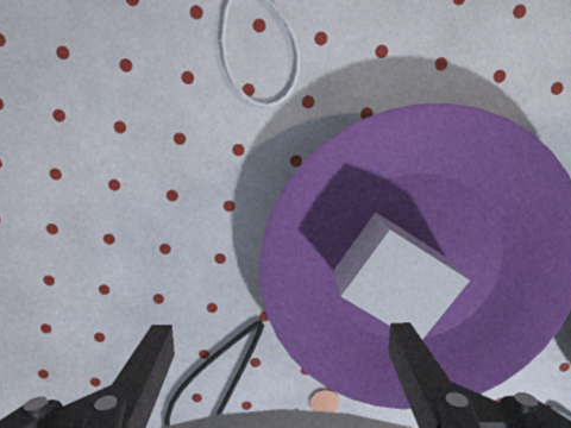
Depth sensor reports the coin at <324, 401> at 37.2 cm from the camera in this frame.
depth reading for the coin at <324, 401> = 37.2 cm
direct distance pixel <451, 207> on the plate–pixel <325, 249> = 9.7 cm
